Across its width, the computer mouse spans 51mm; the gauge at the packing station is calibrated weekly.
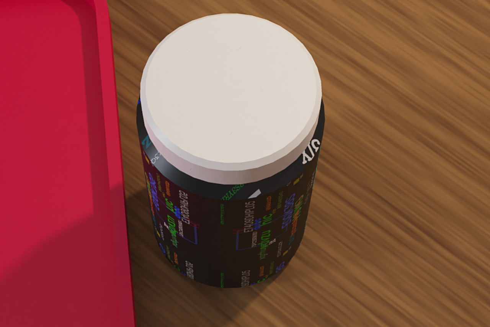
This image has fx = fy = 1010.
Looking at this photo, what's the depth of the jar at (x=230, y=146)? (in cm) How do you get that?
True size ≈ 6.6 cm
Edges: (138, 136), (317, 164)
Apparent size = sqrt((317 - 138)^2 + (164 - 136)^2) = 181 px
Distance = focal length * true size / apparent size = 1010 * 6.6 / 181 = 36.8 cm
